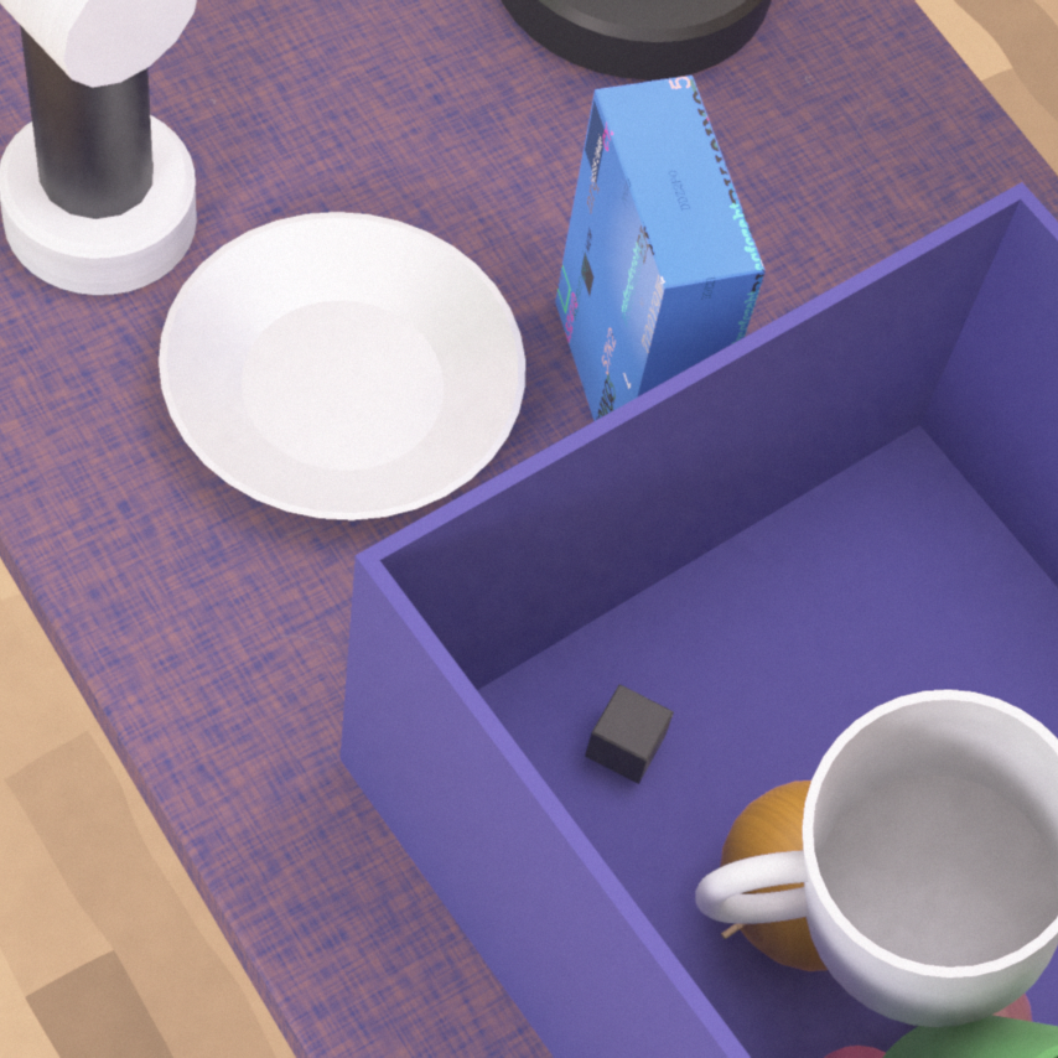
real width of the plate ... 14.9 centimeters
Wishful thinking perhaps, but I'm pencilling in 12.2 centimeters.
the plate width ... 14.9 centimeters
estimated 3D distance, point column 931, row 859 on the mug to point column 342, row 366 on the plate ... 34.6 centimeters
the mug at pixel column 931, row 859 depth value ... 88.4 centimeters
